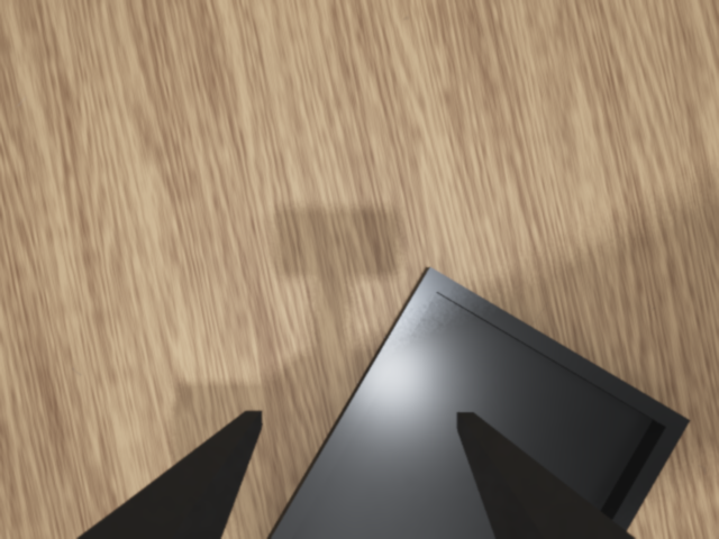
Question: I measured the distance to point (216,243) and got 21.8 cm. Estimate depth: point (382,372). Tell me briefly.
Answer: Depth: 20.5 cm.

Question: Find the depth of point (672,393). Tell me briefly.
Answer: That's 22 cm.

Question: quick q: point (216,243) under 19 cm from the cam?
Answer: no

